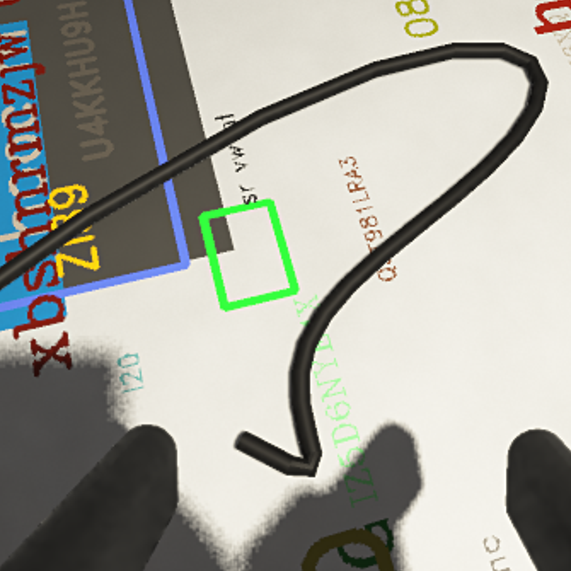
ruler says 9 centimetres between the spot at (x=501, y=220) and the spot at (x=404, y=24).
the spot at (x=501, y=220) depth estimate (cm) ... 23
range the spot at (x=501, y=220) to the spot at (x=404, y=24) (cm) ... 9
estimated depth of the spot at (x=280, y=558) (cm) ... 19
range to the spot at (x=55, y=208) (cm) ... 23
